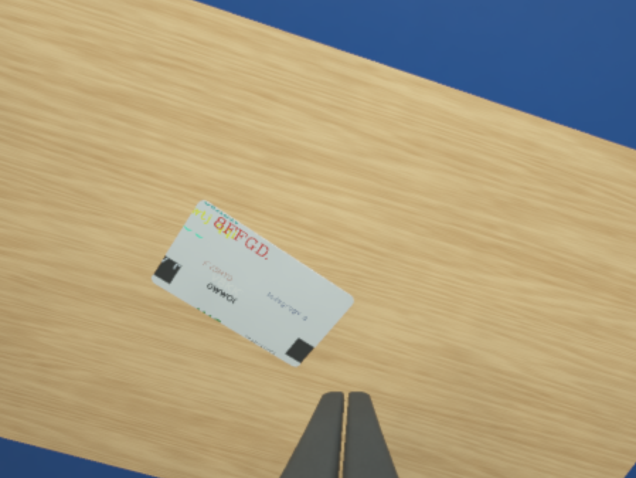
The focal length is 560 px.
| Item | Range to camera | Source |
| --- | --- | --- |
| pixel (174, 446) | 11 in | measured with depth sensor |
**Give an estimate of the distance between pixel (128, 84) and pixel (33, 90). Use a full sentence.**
In the real scene, pixel (128, 84) and pixel (33, 90) are separated by 1.4 in, point to point.

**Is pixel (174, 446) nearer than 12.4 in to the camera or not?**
Yes.

